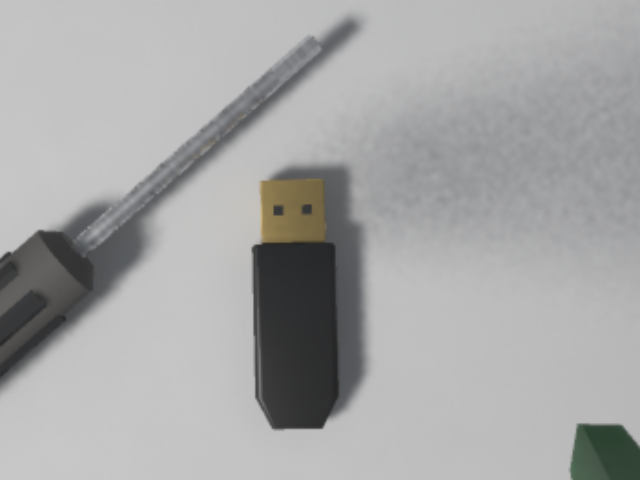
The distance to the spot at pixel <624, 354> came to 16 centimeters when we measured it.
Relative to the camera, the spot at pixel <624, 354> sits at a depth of 16 centimeters.
